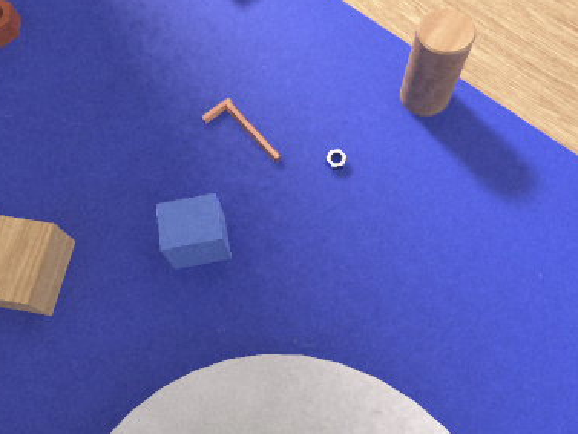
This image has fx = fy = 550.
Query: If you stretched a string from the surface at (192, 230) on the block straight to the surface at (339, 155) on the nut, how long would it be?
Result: 9.3 cm.
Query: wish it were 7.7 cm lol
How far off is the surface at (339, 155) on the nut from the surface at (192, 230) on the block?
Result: 9.3 cm.
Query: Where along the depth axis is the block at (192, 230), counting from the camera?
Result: 25.5 cm.
